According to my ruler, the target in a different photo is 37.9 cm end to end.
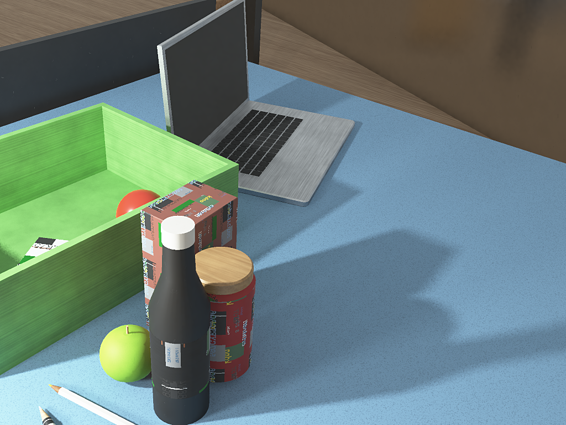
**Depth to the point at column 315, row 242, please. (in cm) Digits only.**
99.3

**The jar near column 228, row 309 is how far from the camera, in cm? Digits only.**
68.1

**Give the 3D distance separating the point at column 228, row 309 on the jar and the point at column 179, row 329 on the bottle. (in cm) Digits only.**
7.5

